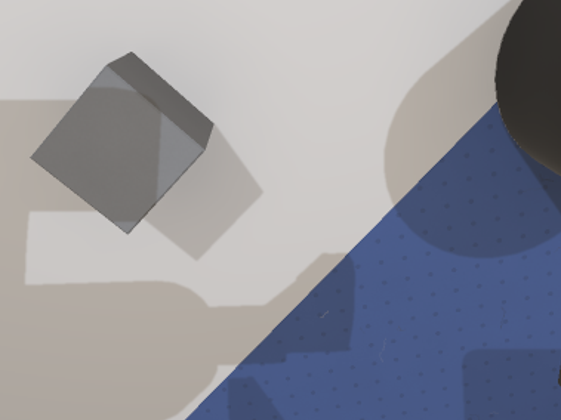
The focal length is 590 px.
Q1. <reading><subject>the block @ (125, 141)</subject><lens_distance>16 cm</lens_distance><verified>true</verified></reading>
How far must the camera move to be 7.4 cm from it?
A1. 8.6 cm

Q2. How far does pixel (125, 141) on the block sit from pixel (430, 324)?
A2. 13.3 cm

